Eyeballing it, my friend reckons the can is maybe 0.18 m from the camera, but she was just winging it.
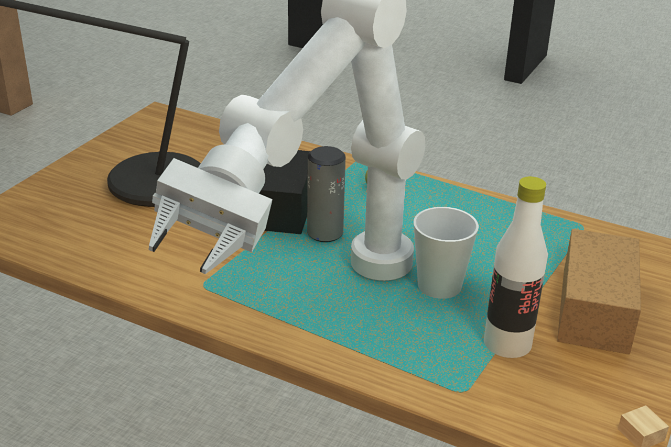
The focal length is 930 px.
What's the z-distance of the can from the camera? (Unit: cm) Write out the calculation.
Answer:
Physical span ~ 5.2 cm
Edge pixels: (307, 193), (344, 194)
Apparent span = sqrt((344 - 307)**2 + (194 - 193)**2) = 37 px
Distance = focal length * physical span / apparent span = 930 * 5.2 / 37 = 130.7 cm
